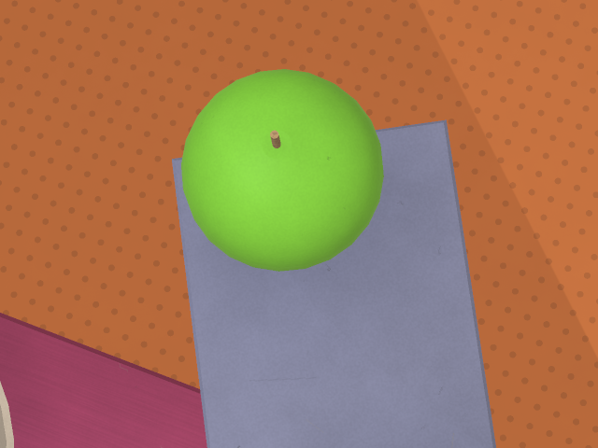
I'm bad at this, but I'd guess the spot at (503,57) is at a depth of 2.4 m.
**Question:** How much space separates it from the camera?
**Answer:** Maybe 2.007 m.

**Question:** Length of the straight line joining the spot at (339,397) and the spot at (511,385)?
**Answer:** 1.162 m

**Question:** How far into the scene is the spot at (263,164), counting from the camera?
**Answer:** The depth is 0.753 m.

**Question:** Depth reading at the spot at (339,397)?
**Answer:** Maybe 0.791 m.

